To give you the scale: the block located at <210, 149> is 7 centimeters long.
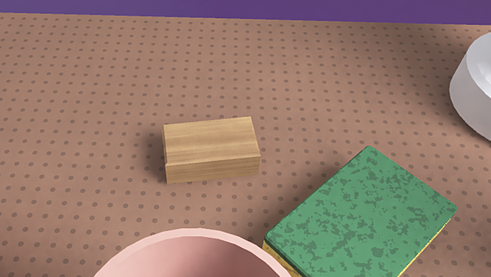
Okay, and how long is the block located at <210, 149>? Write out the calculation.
True size = 7.0 cm (given)
There's nothing to calculate: the length is 7.0 cm.
